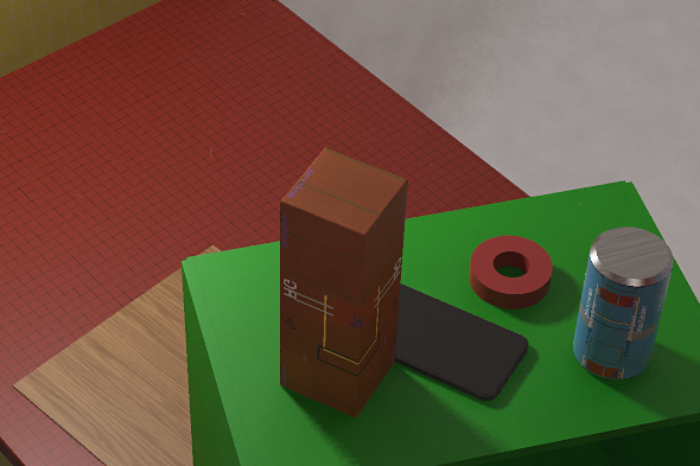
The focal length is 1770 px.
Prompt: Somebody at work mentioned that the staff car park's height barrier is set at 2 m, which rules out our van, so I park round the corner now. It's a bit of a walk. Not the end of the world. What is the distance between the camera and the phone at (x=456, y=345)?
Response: 1.5 m.

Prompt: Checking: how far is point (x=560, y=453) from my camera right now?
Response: 1.83 m.

